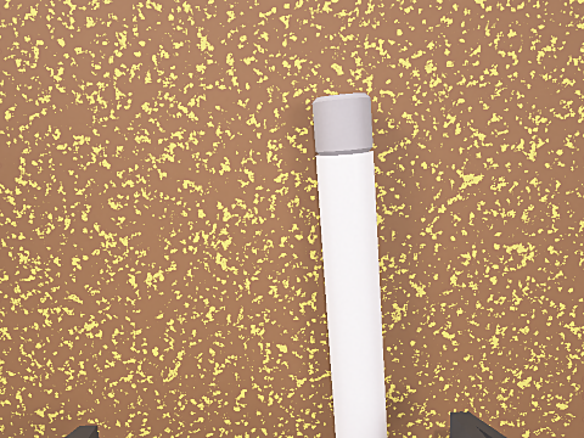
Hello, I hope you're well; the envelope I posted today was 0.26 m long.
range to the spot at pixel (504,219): 0.12 m
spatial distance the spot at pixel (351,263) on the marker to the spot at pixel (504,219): 0.042 m
